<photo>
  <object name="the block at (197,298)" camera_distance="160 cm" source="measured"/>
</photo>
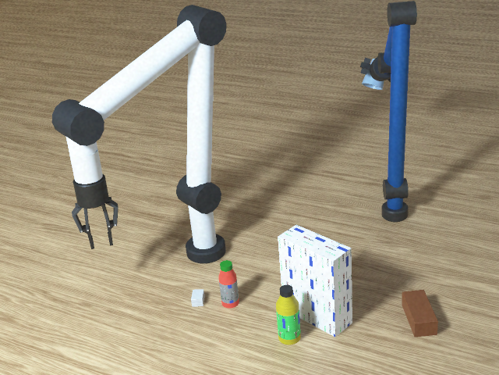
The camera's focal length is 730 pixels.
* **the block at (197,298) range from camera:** 160 cm
